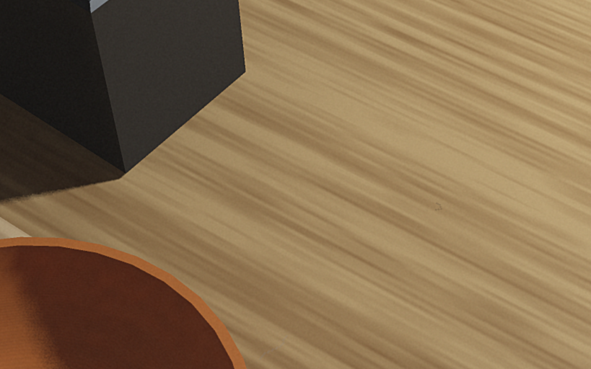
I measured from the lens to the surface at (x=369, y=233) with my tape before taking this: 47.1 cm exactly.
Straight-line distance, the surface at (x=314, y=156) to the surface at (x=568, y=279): 10.7 cm.
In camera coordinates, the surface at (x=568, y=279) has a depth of 45.4 cm.
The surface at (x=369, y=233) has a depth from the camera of 47.1 cm.
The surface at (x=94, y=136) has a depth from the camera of 49 cm.
